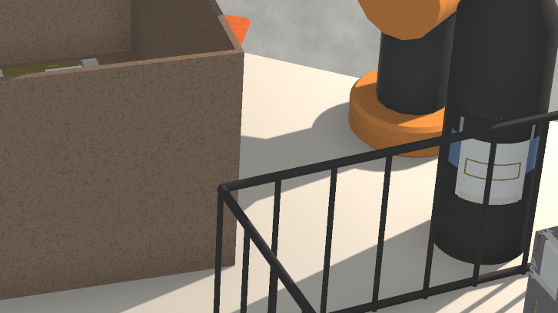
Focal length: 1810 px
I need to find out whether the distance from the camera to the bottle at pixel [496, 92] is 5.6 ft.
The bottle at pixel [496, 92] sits 5 ft from the camera.
